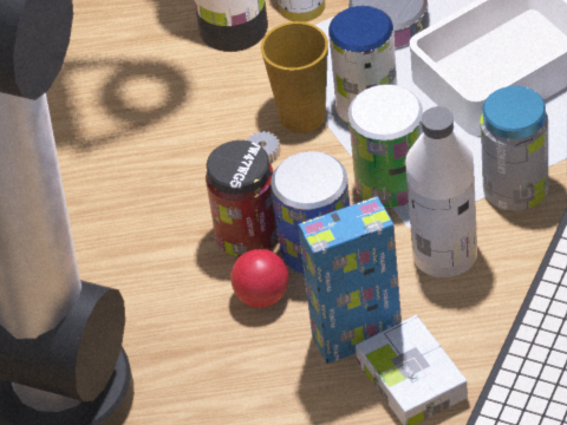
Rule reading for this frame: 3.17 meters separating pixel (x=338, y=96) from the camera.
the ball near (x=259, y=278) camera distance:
2.96 meters
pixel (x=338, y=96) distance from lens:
3.17 meters
